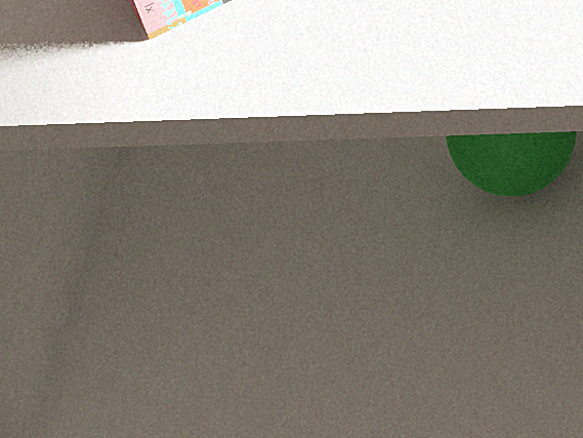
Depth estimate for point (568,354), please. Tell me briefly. Roughly 1.91 m from the viewpoint.
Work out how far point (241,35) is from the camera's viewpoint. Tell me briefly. It's 1.79 m away.
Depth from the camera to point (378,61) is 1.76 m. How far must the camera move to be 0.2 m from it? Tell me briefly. Going by the figure you gave, it's 1.56 m.
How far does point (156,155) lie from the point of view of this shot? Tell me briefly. The depth is 2.06 m.
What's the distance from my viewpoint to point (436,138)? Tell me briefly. Depth: 2.02 m.
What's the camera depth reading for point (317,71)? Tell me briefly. The camera is 1.77 m from point (317,71).
